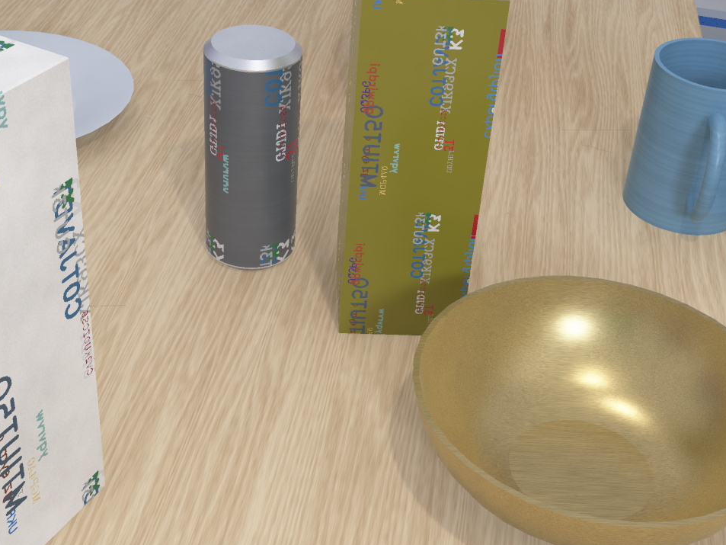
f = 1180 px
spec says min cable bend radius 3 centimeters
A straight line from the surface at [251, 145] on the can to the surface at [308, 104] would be 24 centimeters long.
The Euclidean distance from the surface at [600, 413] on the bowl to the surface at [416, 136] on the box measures 17 centimeters.
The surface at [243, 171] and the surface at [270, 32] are 8 centimeters apart.
